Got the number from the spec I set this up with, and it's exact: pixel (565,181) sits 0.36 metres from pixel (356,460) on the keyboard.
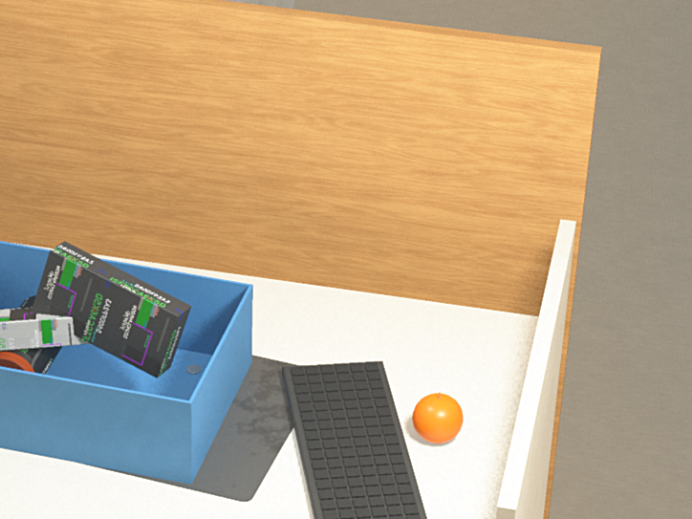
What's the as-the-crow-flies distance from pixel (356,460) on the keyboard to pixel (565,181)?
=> 0.36 metres.
